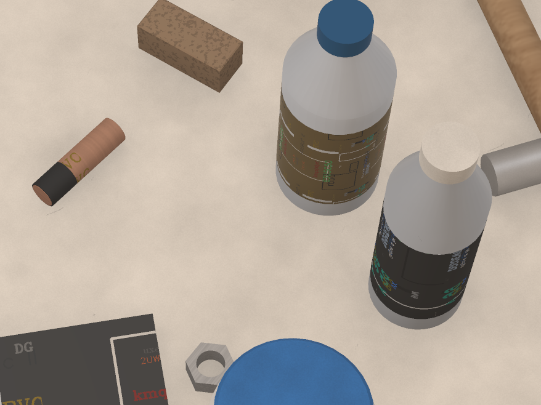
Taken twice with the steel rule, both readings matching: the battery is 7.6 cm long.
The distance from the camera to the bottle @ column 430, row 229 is 100.5 cm.
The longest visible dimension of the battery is 7.6 cm.
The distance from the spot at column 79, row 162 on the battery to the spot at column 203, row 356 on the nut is 16.7 cm.
